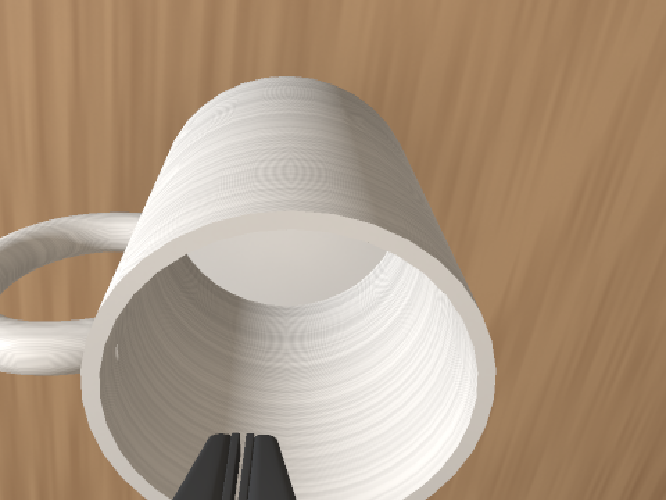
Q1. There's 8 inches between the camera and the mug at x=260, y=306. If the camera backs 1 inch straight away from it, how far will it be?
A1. 9 inches

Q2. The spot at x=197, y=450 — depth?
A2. roughly 6 inches

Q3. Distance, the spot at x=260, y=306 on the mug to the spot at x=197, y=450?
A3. roughly 3 inches

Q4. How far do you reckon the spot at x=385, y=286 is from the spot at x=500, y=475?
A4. roughly 4 inches

